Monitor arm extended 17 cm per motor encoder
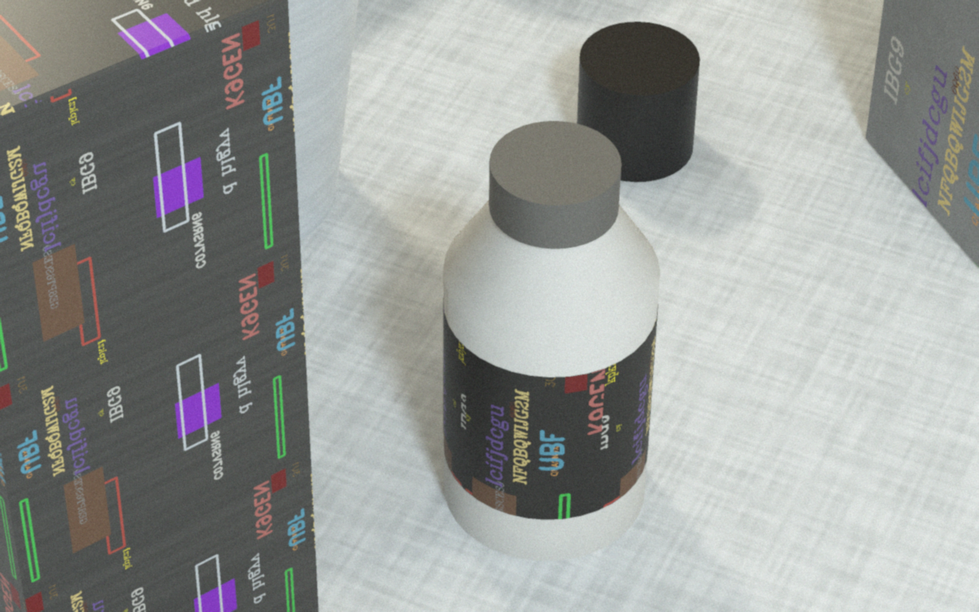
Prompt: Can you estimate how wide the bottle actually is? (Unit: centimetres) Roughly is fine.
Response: About 5 cm

